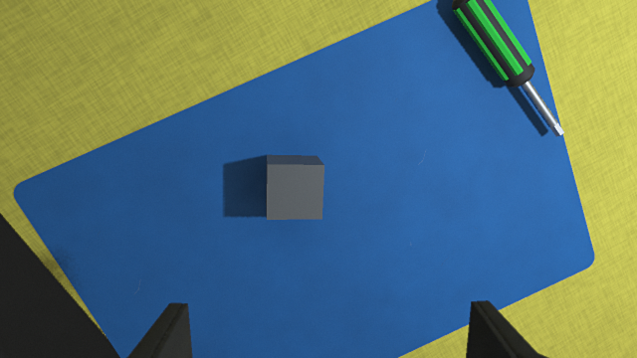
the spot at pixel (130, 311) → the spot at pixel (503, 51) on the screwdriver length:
33.2 centimeters
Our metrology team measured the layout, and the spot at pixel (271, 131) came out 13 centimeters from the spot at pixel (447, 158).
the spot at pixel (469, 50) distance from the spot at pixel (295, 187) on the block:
15.6 centimeters
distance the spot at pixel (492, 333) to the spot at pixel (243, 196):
21.1 centimeters
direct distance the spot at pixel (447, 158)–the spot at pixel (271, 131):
13 centimeters
